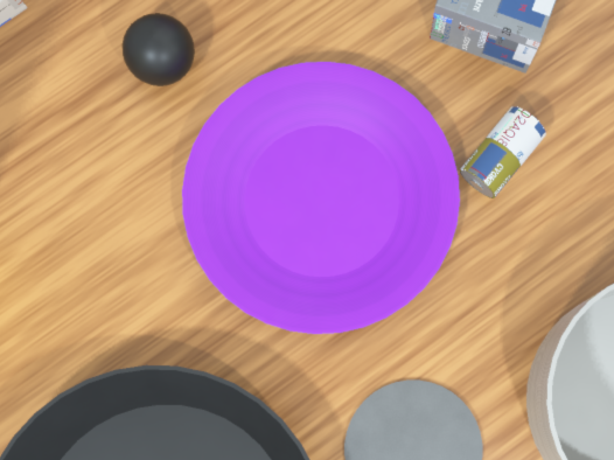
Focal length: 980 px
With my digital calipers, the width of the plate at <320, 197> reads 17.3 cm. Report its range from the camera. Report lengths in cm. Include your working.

Physical size = 17.3 cm (given)
Opposite edges: (182, 197), (459, 197)
Size in the image = 459 - 182 = 277 px
Depth = focal length * physical size / size in the image = 980 * 17.3 / 277 = 61.2 cm
